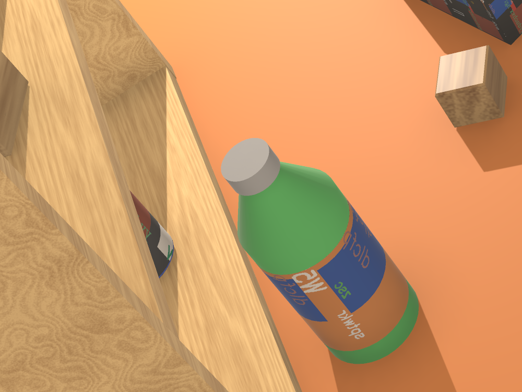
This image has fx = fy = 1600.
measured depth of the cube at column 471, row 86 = 40.1 inches
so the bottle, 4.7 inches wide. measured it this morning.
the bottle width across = 4.7 inches
